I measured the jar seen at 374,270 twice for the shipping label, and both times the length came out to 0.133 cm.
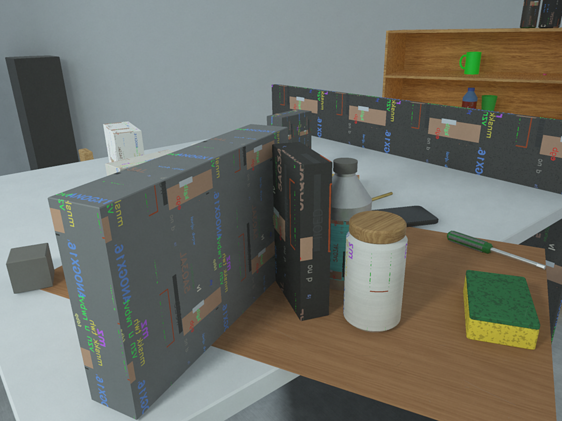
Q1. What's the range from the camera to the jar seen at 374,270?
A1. 0.479 metres or so.

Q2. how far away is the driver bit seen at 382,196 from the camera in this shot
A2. Roughly 0.915 metres from the viewpoint.

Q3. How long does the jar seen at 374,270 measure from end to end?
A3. Roughly 0.133 metres. The 0.133 cm figure must have the wrong number or unit.

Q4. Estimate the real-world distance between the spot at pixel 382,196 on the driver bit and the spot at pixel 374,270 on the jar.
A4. 0.457 metres or so.

